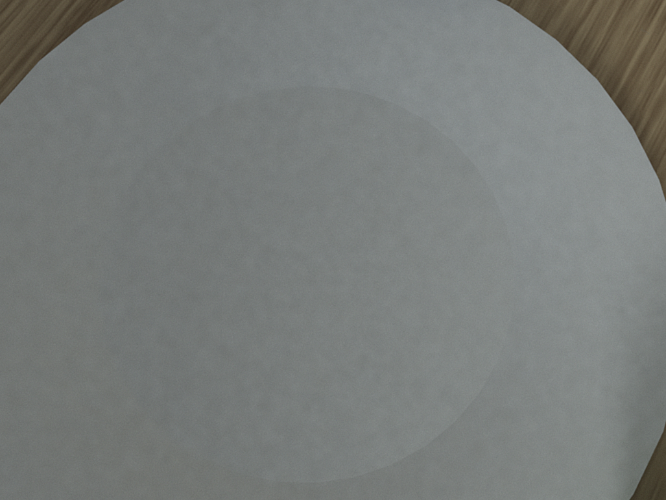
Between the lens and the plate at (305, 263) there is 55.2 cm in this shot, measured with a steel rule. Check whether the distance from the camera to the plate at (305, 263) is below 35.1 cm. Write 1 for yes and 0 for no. 0
